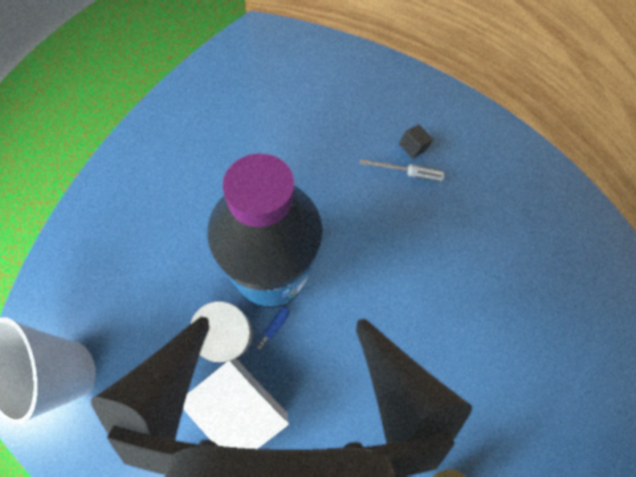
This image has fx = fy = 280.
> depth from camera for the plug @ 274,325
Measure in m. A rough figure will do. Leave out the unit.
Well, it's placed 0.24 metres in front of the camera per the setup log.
0.24
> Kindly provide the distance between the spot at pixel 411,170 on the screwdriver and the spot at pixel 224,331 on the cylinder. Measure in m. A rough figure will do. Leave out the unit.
0.26
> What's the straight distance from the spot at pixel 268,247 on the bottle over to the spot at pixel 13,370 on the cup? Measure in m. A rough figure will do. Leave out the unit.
0.29
